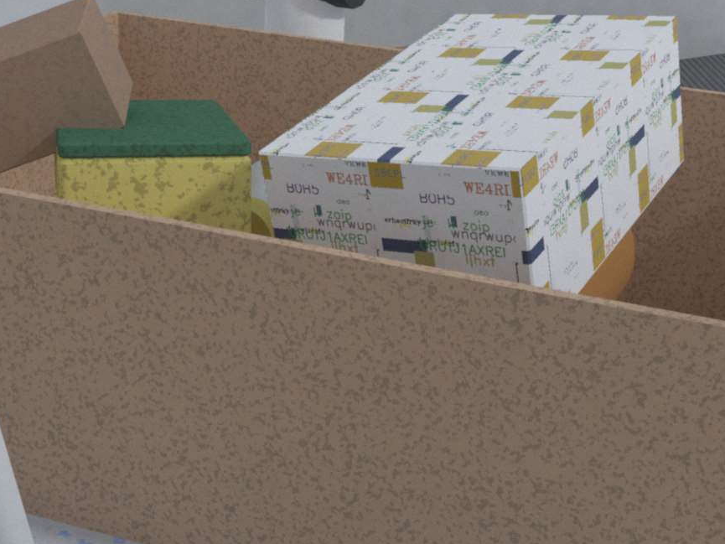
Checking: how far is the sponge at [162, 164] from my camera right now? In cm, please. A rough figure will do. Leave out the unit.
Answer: 55
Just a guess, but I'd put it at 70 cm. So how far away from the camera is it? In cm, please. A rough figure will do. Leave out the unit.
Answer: 55
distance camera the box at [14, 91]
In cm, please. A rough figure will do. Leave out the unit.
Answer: 56
